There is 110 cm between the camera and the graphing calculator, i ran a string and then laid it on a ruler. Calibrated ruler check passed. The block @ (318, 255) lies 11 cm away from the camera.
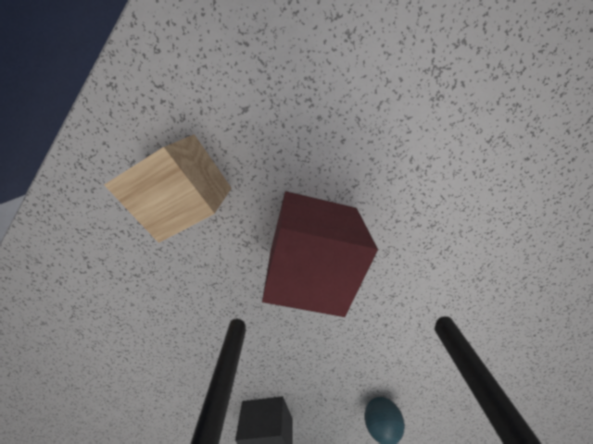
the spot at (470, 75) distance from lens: 12 cm
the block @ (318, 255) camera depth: 11 cm
